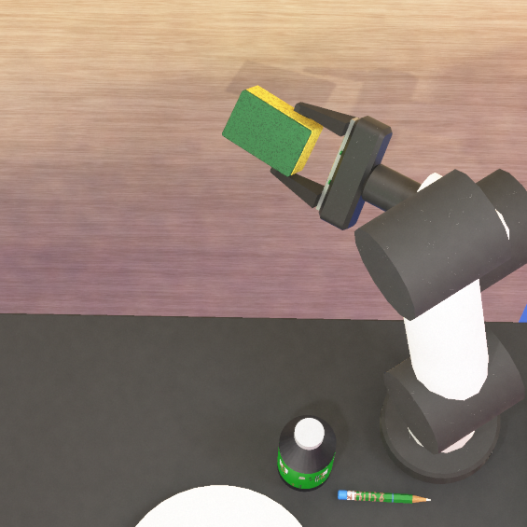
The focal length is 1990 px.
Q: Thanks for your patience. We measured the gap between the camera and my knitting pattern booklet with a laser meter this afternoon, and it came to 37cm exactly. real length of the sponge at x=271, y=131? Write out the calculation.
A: Distance from the camera ≈ 206.2 cm
Endpoints: (234, 106), (310, 154)
Size in pixels = √((310 - 234)² + (154 - 106)²) = 90 px
Physical size = distance from the camera · size in pixels / focal length = 206.2 · 90 / 1990 = 9.3 cm
